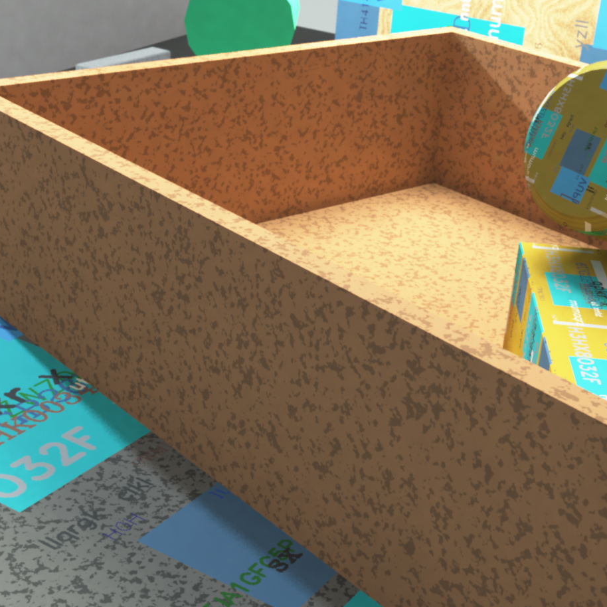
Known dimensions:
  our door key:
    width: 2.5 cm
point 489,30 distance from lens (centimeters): 121.7
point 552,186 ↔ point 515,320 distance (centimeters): 7.2
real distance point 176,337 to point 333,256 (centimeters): 26
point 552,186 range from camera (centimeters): 57.6
